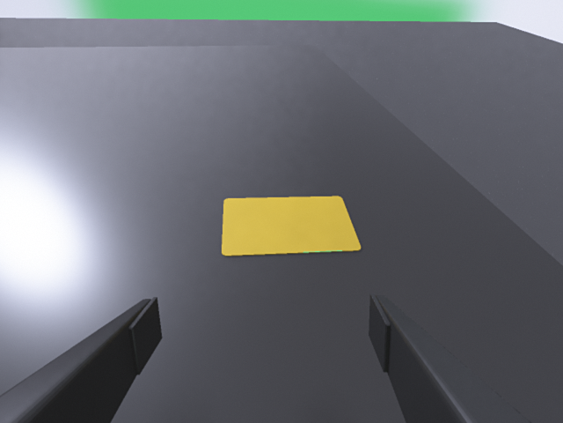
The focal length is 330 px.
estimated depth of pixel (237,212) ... 22.6 centimeters
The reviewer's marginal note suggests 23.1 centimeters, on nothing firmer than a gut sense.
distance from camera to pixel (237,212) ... 22.6 centimeters
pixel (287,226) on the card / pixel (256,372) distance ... 9.5 centimeters
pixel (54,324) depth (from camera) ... 15.9 centimeters
